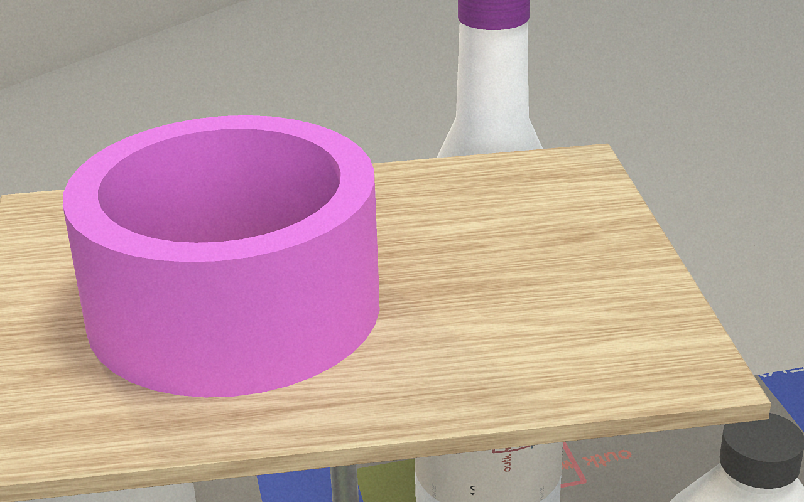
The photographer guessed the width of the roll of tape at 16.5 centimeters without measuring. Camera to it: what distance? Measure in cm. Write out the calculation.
Actual size: about 9.3 cm
Endpoints: (73, 263), (376, 249)
Size in the image = sqrt((376 - 73)^2 + (263 - 249)^2) = 303 px
Focal length: about 1280 px
Distance from the camera = focal length * actual size / size in the image = 1280 * 9.3 / 303 = 39.3 cm
